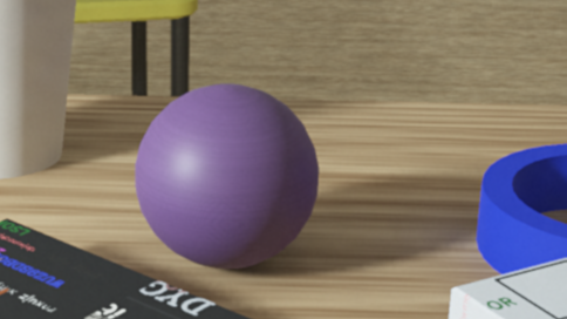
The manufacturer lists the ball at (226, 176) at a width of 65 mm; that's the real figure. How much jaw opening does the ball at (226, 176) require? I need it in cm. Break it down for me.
True span ~ 6.5 cm, as given
Answer: 6.5 cm
